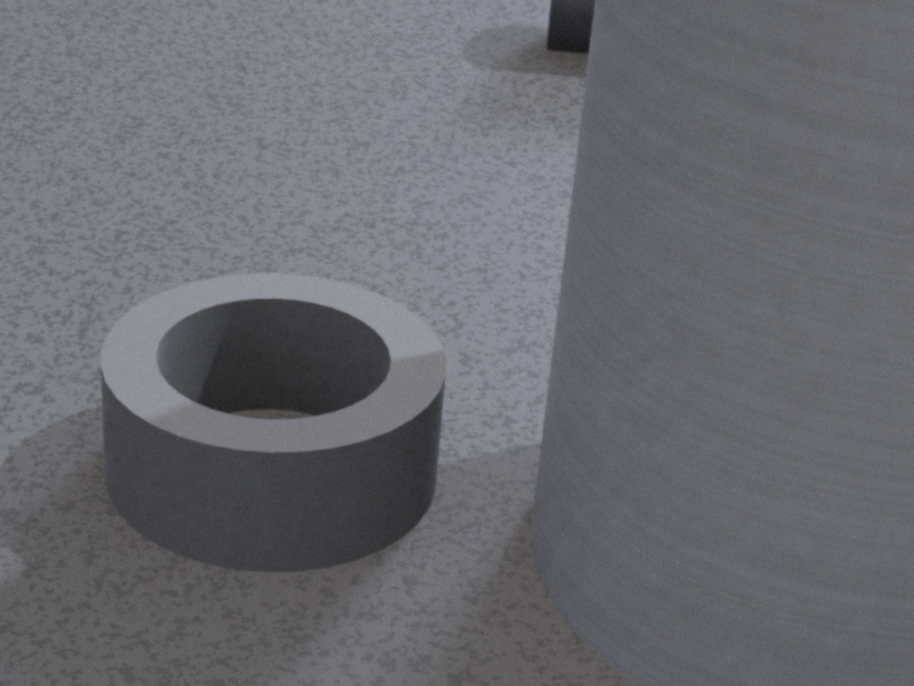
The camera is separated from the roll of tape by 0.227 m.
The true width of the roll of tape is 0.045 m.
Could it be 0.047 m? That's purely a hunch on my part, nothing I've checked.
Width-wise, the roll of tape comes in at 0.045 m.
